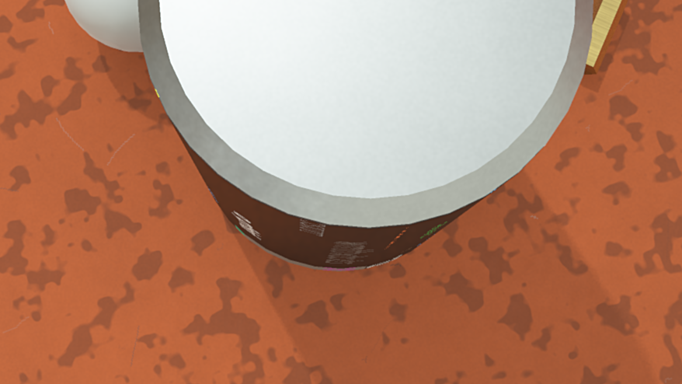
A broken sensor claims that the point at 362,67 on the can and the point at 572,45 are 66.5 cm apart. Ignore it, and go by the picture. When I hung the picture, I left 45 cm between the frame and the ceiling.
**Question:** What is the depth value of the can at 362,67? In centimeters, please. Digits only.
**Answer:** 15.5

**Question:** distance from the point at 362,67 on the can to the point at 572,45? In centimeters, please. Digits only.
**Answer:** 3.3

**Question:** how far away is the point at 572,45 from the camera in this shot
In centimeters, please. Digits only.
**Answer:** 15.8

